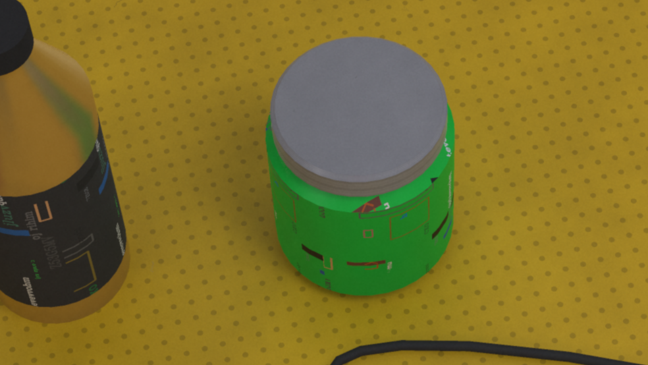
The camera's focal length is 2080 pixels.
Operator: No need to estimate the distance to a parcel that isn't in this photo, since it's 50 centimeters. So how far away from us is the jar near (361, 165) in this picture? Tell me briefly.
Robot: The camera depth at the jar near (361, 165) is 83.7 centimeters.
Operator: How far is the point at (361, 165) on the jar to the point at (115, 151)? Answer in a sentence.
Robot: From the point at (361, 165) on the jar to the point at (115, 151) it is 16.7 centimeters.
